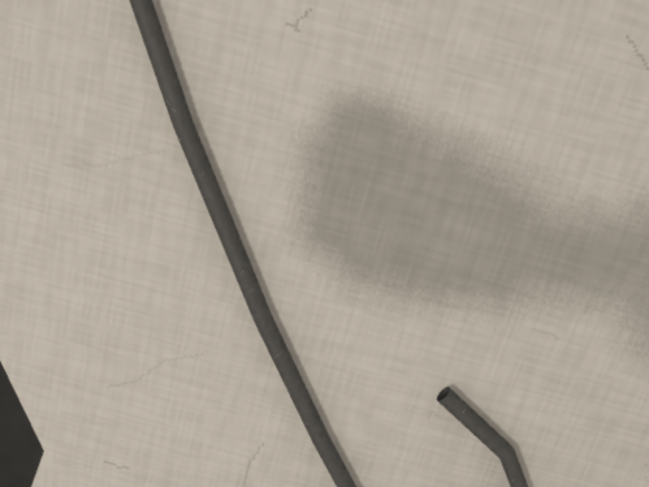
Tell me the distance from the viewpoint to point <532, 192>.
It's roughly 20.5 cm from the lens.
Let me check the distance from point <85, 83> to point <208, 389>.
It comes to 9 cm.
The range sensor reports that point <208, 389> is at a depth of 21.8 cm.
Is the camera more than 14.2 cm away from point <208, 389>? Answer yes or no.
Yes
